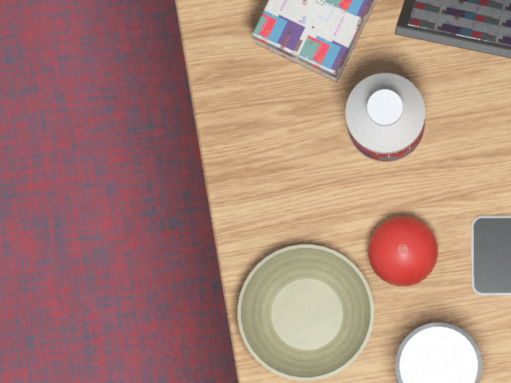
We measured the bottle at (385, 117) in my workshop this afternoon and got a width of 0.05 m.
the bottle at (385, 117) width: 0.05 m
